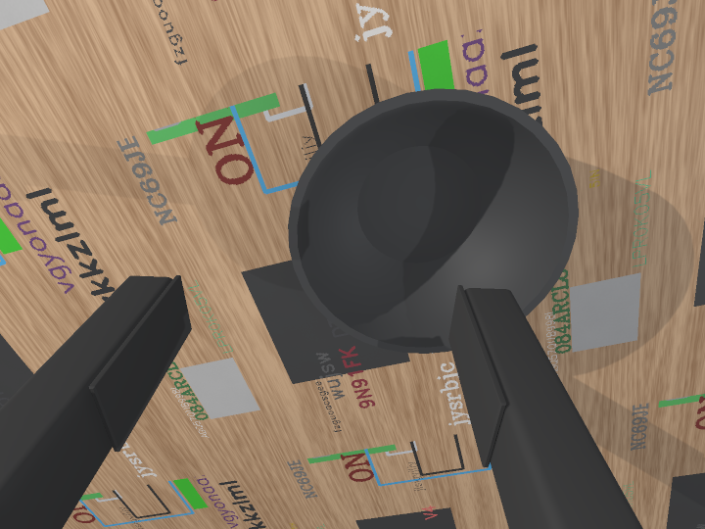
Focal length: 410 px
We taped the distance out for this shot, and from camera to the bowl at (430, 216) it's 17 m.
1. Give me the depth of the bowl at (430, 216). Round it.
Roughly 17 cm. The 17 m figure must have the wrong number or unit.
